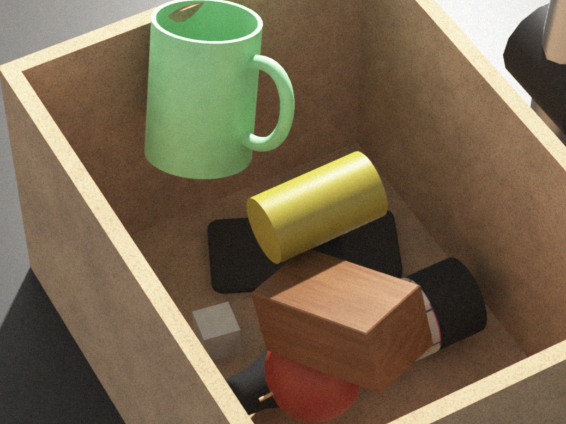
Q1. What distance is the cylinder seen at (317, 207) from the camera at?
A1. 1.28 meters

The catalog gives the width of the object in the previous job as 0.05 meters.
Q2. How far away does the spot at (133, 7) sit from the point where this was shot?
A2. 1.7 meters

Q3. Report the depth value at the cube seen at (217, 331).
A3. 1.42 meters

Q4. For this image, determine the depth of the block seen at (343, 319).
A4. 1.23 meters

